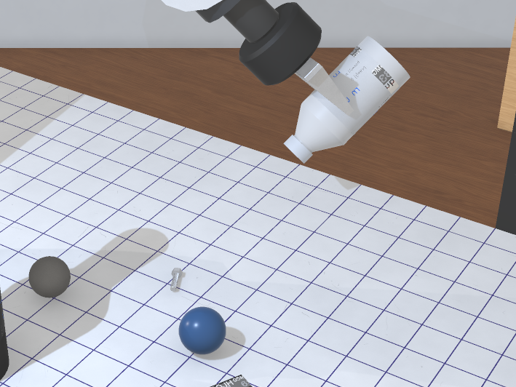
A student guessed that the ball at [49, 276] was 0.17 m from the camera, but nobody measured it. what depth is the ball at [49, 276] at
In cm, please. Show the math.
Actual size ≈ 3.9 cm
Edges: (28, 276), (70, 276)
Size in the image = 70 - 28 = 42 px
Focal length ≈ 1120 px
Distance from the camera = focal length · actual size / size in the image = 1120 · 3.9 / 42 = 104.0 cm
